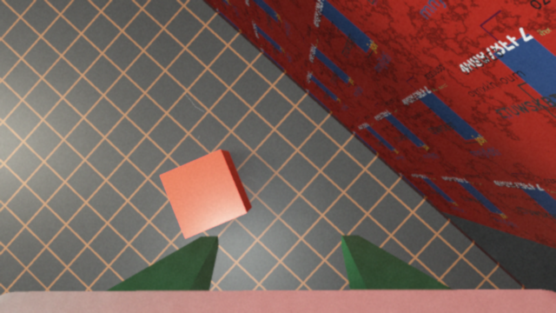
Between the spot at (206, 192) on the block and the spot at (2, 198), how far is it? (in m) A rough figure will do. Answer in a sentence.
My estimate is 0.16 m.
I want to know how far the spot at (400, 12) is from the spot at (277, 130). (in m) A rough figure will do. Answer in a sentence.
That's roughly 0.2 m.
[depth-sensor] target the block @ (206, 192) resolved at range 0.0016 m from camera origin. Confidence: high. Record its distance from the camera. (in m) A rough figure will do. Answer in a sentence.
That 0.0016 m doesn't fit this picture. I'd estimate 0.21 m.
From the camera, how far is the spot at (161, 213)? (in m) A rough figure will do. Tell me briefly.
Roughly 0.24 m.
